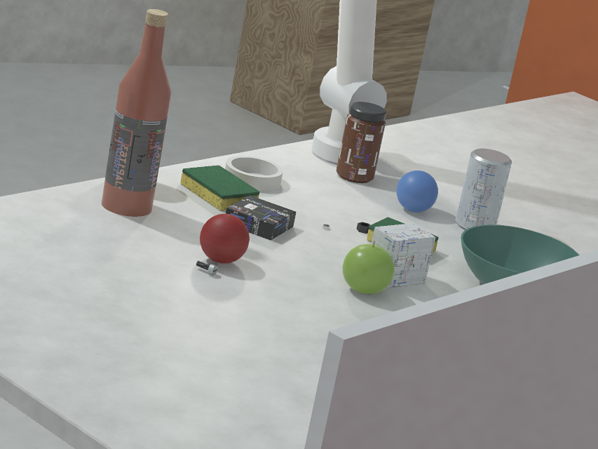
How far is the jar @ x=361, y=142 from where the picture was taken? 2.93 m
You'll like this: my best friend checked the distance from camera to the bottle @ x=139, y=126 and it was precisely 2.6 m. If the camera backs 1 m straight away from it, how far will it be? 3.6 m
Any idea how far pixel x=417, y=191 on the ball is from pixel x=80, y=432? 0.95 m
